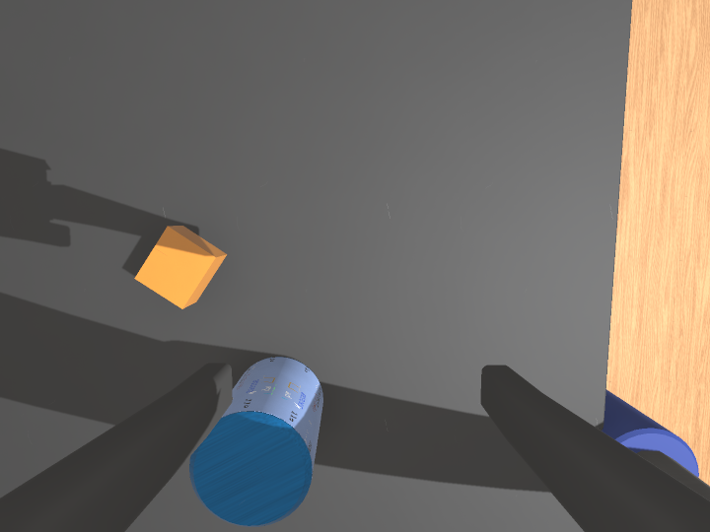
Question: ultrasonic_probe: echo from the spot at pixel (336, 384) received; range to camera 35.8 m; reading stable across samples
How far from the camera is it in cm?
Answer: About 35.8 cm, going by the photo. Is 35.8 m a typo?

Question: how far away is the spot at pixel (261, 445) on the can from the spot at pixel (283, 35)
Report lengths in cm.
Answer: Looks like 29.7 cm.

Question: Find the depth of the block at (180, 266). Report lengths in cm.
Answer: The camera is 31.7 cm from the block at (180, 266).

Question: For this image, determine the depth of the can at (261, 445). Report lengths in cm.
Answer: Depth: 24.7 cm.

